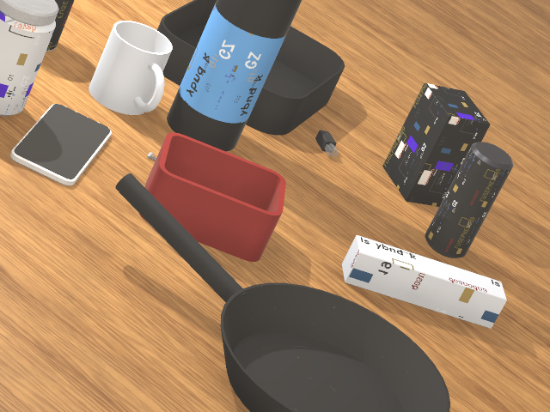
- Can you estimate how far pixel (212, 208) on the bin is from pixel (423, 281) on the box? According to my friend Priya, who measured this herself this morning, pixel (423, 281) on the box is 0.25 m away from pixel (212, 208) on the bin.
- 0.25 m
